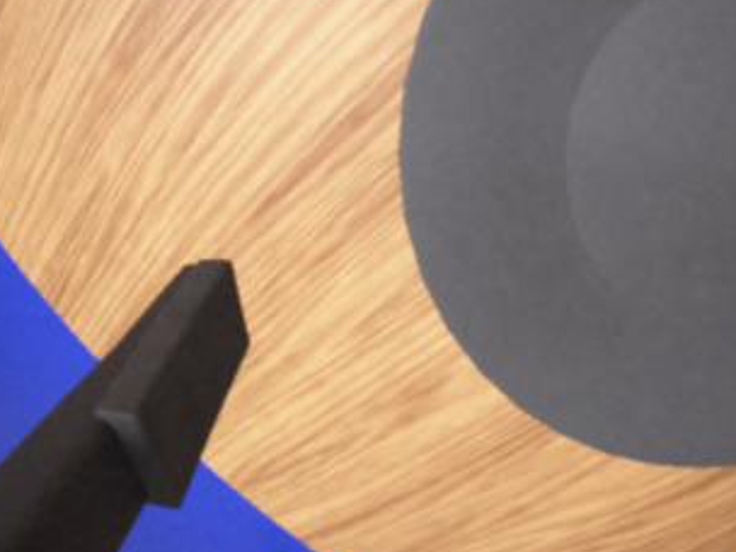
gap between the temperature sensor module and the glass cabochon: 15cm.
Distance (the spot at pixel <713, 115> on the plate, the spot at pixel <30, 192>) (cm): 30.1
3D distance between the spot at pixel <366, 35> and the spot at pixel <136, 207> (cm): 12.8
